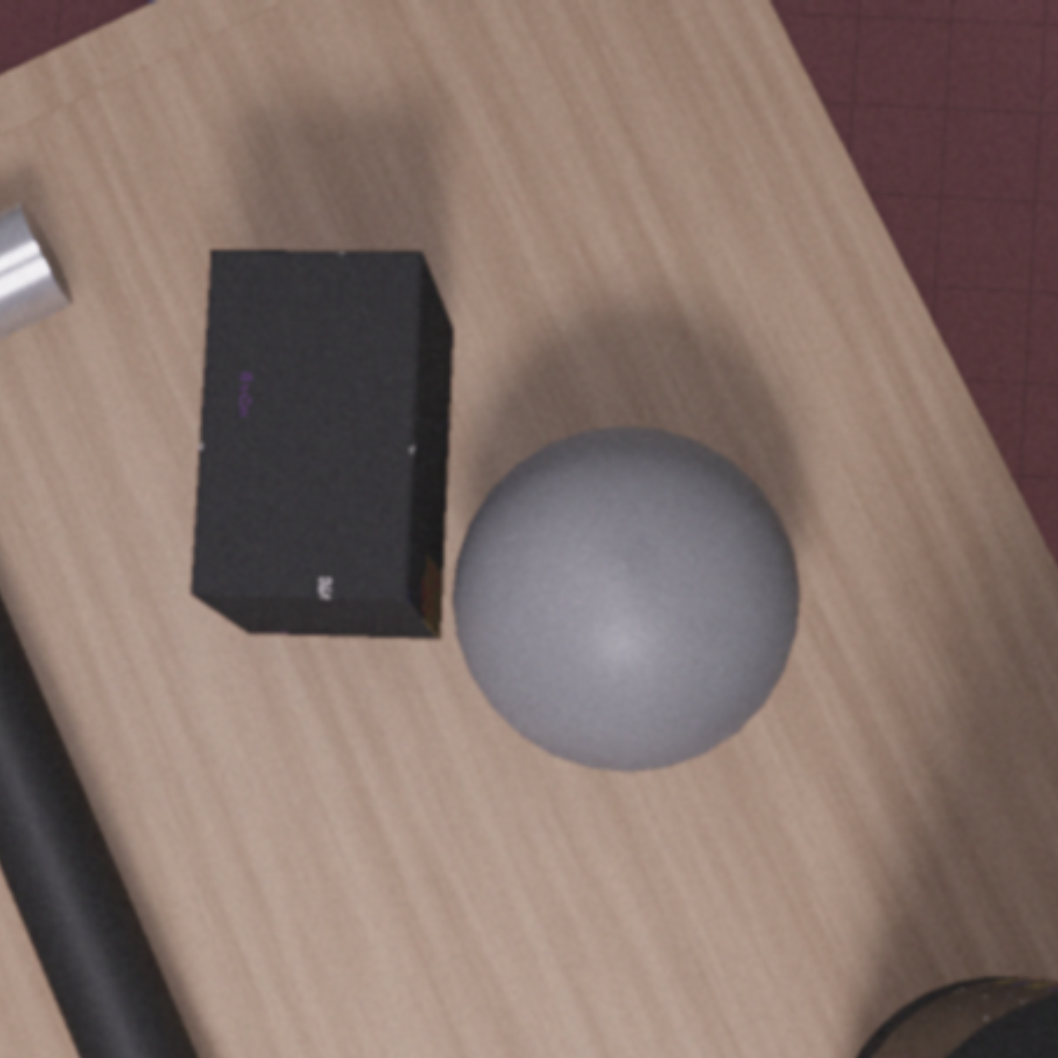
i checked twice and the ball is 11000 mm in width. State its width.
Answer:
About 72 mm, going by the photo. Is 11000 mm a typo?
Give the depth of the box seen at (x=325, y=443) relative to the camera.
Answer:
498 mm
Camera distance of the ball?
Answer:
477 mm
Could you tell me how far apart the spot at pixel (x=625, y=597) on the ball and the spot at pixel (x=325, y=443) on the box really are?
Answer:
72 mm
